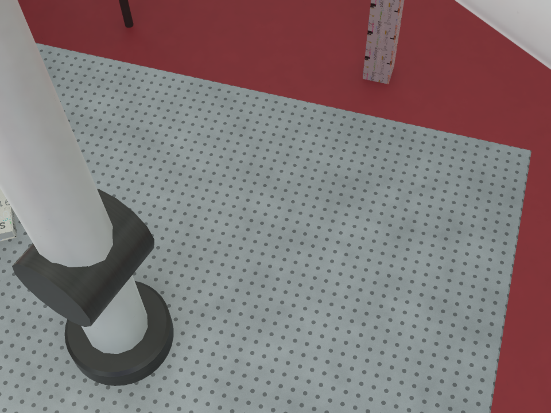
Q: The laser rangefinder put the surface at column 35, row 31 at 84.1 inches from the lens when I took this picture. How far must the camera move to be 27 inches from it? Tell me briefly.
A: It works out to 57.1 inches.
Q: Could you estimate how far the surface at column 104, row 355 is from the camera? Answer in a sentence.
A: Seen from the camera, the surface at column 104, row 355 lies at a depth of 28.2 inches.
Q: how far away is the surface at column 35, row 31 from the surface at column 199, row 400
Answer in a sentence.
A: Between the surface at column 199, row 400 and the surface at column 35, row 31, the distance is 66.1 inches.
